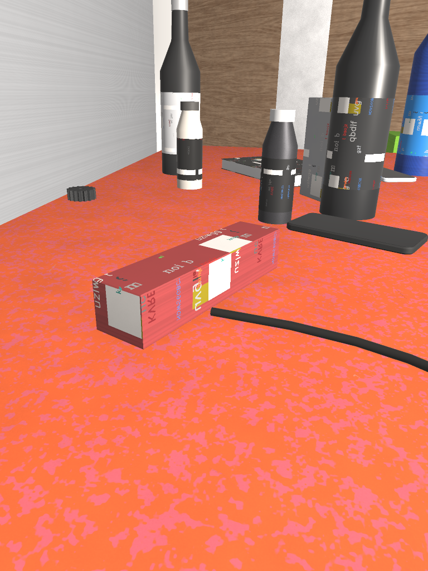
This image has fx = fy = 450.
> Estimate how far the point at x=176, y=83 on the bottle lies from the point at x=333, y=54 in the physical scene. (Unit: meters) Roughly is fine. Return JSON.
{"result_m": 3.51}
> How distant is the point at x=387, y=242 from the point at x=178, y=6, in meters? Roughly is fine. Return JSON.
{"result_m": 0.59}
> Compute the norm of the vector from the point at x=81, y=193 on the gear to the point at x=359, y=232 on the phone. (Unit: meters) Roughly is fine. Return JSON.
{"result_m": 0.4}
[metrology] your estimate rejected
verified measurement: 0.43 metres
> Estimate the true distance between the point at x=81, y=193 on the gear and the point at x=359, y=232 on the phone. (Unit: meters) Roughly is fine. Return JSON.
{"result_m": 0.43}
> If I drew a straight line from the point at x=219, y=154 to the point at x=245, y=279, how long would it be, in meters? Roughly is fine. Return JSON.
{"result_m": 0.95}
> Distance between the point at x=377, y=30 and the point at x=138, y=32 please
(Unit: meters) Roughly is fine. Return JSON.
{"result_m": 0.89}
